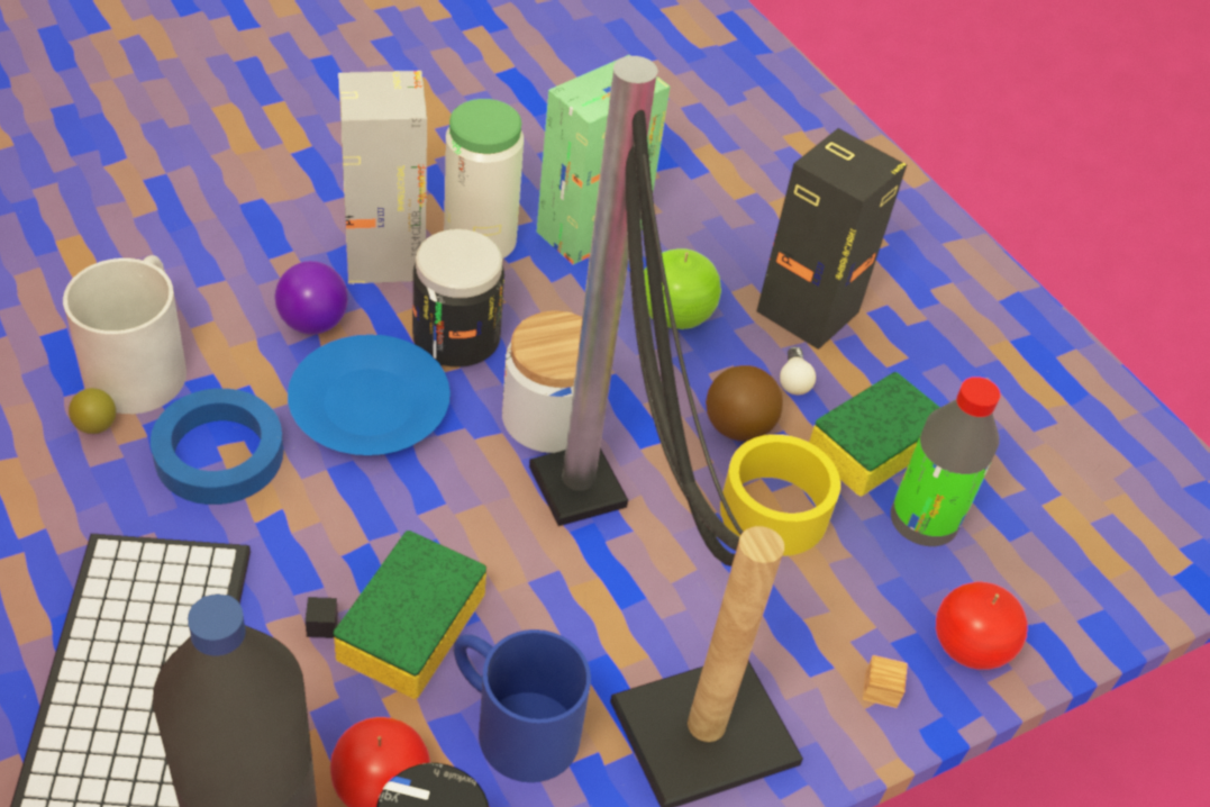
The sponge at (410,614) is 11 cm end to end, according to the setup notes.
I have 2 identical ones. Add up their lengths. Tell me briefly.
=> It works out to 22 cm.
